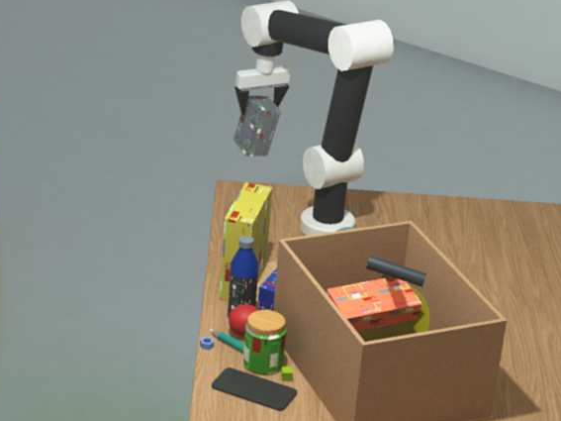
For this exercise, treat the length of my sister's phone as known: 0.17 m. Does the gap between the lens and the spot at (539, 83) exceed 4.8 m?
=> yes
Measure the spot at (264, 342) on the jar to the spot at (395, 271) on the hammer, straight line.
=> around 0.33 m
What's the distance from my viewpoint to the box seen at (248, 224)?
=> around 3.24 m
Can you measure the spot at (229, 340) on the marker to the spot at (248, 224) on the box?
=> around 0.25 m
